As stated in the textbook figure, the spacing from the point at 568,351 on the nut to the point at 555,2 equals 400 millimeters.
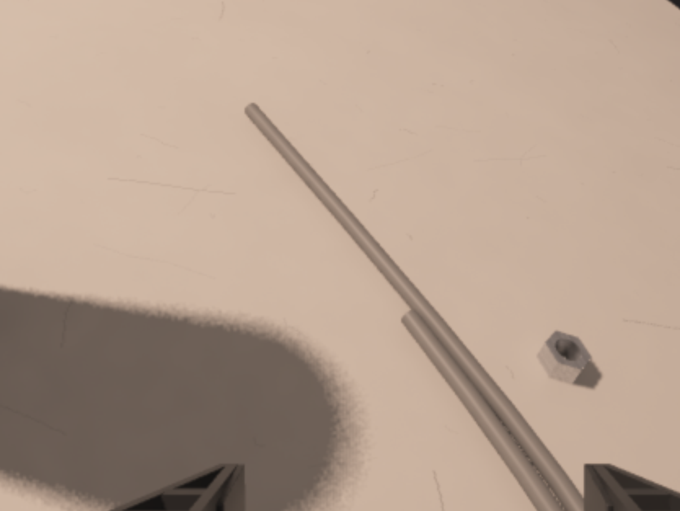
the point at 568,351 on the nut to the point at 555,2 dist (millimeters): 400
